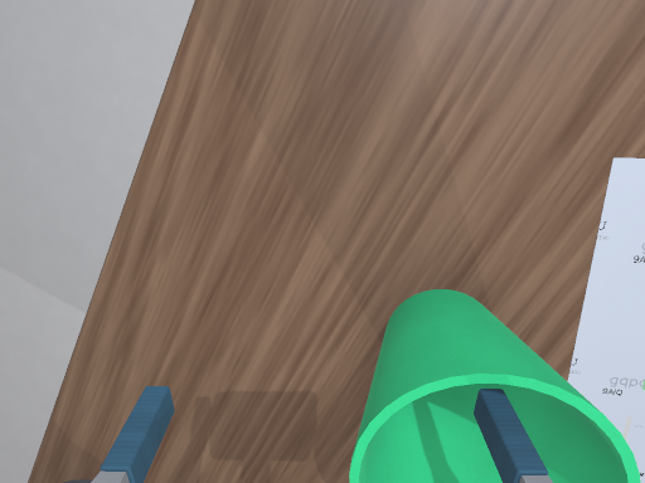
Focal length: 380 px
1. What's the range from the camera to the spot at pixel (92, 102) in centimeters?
98.7
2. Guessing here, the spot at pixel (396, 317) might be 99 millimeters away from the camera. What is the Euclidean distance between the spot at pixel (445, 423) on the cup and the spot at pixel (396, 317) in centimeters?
5.4
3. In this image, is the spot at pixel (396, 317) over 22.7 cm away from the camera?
no
